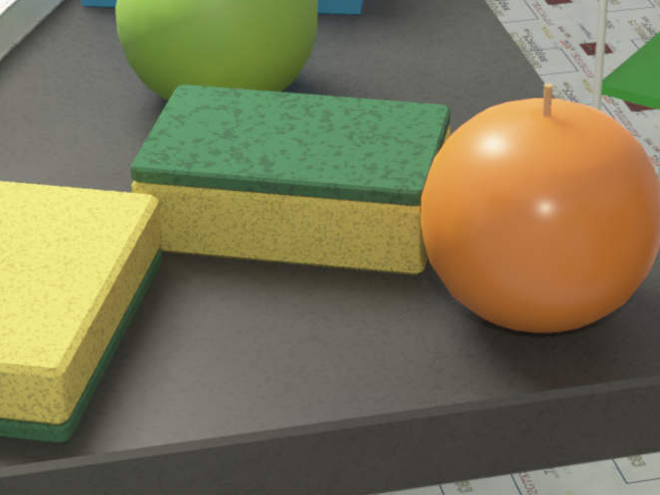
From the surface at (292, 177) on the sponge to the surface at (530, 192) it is 10 cm.
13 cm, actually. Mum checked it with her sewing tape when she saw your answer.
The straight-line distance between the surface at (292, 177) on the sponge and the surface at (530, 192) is 13 cm.
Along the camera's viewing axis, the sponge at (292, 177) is 89 cm out.
